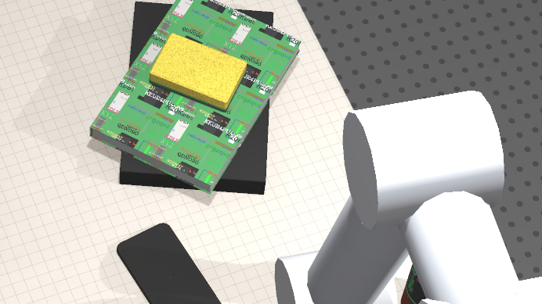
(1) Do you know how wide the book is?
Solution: about 0.6 feet
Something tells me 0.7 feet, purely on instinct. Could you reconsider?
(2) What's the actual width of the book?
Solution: about 0.6 feet
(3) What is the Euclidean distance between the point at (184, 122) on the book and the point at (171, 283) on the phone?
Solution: about 0.7 feet
